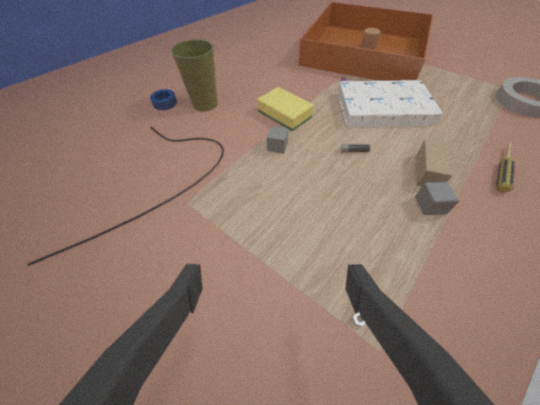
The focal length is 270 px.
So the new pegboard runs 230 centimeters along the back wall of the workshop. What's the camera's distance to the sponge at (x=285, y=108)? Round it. 51 centimeters
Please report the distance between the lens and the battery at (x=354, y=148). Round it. 47 centimeters
